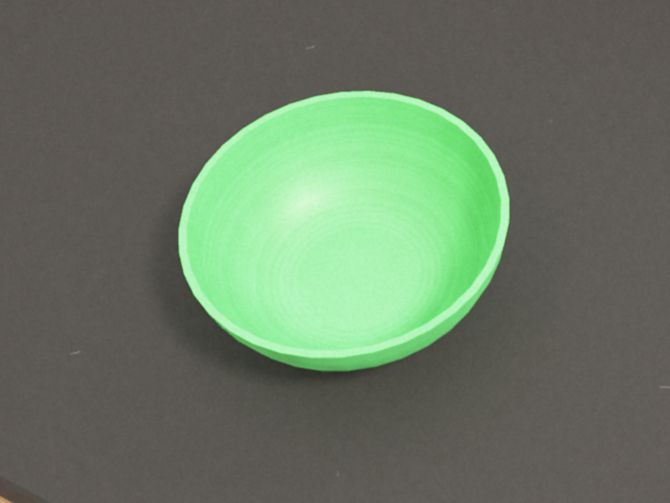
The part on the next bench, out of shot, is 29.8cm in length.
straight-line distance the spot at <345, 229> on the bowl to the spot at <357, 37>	12.4cm.
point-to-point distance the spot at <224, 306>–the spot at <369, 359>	7.3cm.
